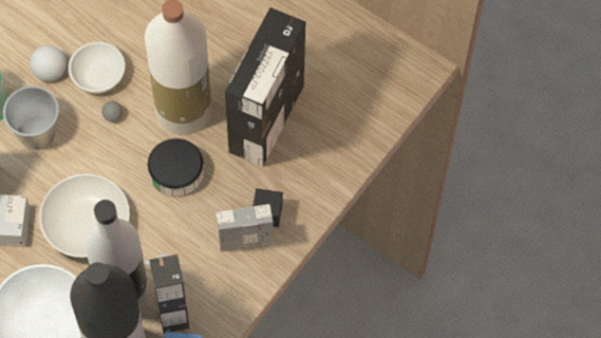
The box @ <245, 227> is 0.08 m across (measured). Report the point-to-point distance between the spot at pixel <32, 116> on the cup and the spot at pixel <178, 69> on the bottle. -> 0.32 m
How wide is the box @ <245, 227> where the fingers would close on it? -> 0.08 m
